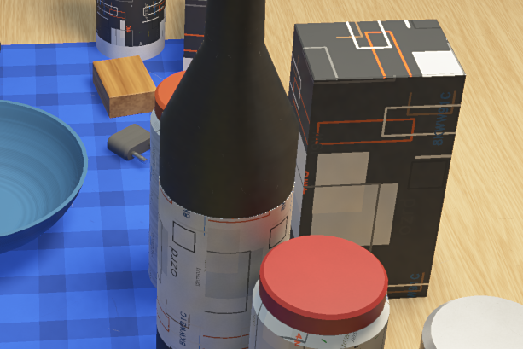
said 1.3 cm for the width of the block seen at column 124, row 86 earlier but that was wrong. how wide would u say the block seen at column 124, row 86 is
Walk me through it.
Distance from the camera ≈ 104.1 cm
Endpoints: (98, 90), (152, 82)
Apparent size = √((152 − 98)² + (90 − 82)²) = 55 px
Focal length ≈ 1280 px
Physical size = distance from the camera × apparent size ÷ focal length = 104.1 × 55 ÷ 1280 = 4.5 cm
